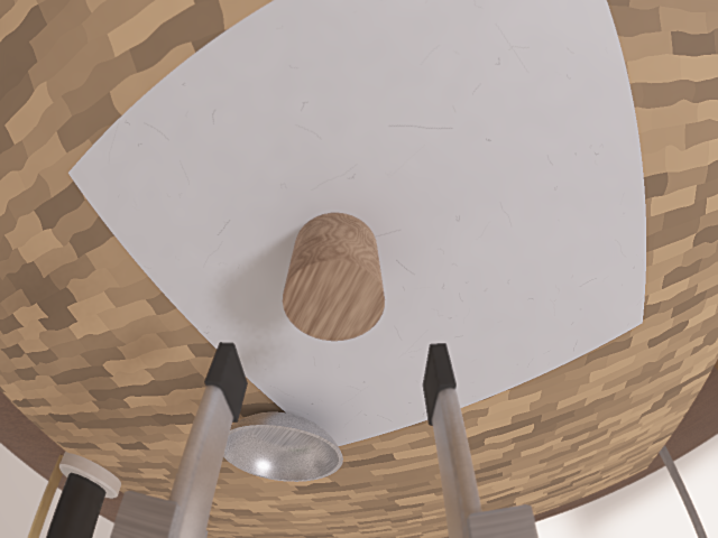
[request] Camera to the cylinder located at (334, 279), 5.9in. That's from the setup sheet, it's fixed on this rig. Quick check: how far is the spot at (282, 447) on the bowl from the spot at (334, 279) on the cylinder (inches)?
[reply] Straight line: 9in.
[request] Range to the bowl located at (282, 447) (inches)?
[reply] 11.9in from the camera.
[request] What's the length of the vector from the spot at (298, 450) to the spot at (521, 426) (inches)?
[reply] Straight line: 8.5in.
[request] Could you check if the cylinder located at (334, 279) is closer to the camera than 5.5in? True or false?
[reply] False.
